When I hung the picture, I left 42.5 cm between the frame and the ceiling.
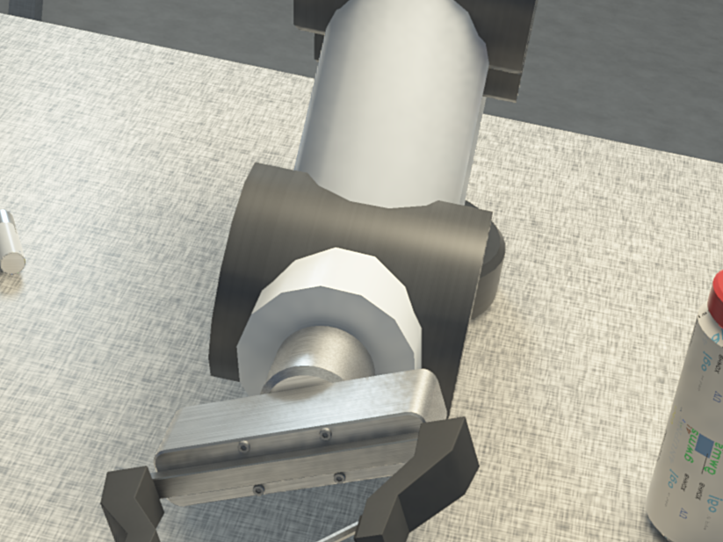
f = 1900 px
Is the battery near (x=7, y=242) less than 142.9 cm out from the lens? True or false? true
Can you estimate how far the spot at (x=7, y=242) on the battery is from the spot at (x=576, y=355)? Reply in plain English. The vector from the spot at (x=7, y=242) on the battery to the spot at (x=576, y=355) has a length of 32.4 cm.
